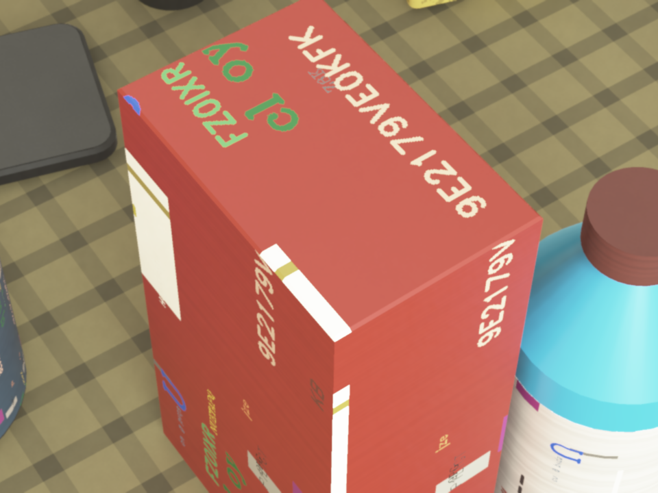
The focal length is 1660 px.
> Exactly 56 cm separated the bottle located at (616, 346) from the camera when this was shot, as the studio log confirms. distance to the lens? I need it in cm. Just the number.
56
